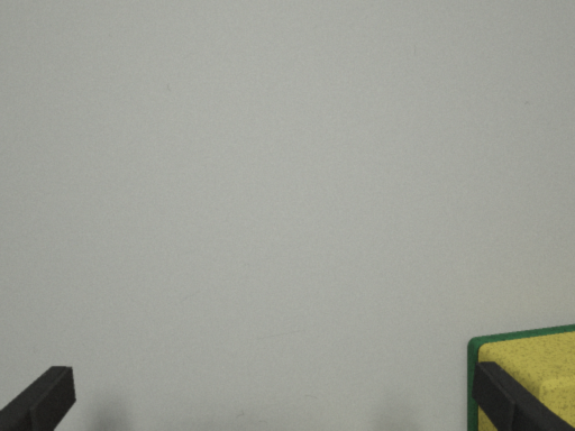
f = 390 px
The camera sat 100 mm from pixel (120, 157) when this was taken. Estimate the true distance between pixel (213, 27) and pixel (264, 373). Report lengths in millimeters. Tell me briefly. 97 mm
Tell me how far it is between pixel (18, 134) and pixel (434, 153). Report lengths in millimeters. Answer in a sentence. It comes to 113 mm.
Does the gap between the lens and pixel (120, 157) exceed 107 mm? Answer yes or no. no
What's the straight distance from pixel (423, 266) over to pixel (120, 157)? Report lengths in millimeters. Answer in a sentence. I get 93 mm.
